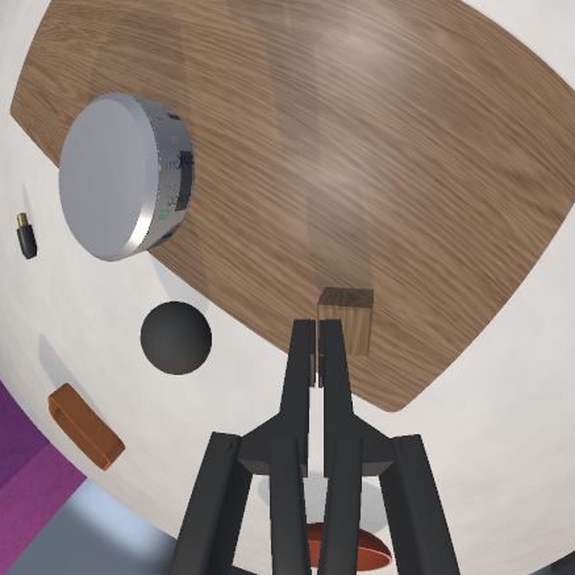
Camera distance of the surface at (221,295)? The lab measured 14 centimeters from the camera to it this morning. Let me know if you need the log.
14 centimeters

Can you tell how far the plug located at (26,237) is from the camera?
around 17.7 centimeters

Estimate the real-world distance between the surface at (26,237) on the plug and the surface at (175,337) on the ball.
around 19.6 centimeters

